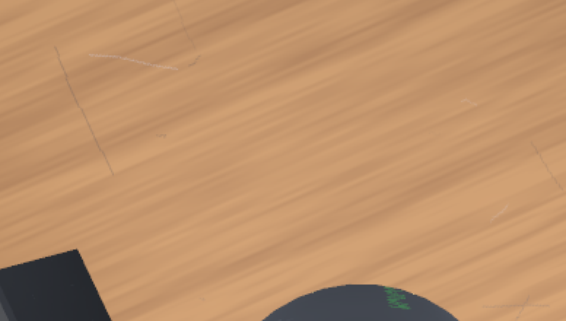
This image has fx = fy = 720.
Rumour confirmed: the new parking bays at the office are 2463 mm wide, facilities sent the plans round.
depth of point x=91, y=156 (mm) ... 167
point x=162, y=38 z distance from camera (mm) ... 166
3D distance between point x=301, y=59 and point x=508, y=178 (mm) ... 54
